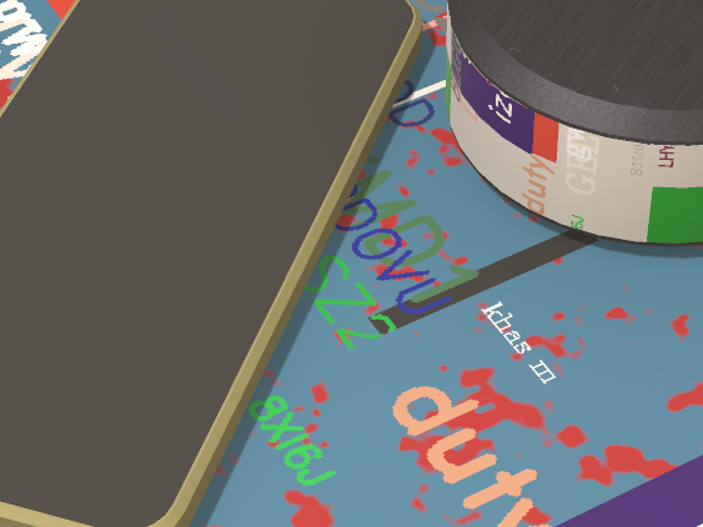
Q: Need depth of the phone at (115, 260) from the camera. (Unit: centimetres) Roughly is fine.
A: Roughly 39 centimeters
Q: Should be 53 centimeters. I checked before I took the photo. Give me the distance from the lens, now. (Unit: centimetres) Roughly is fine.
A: 53 centimeters
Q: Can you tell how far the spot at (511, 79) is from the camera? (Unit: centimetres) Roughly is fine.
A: Roughly 53 centimeters
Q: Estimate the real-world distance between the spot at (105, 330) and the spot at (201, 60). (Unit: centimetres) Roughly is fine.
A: Roughly 11 centimeters
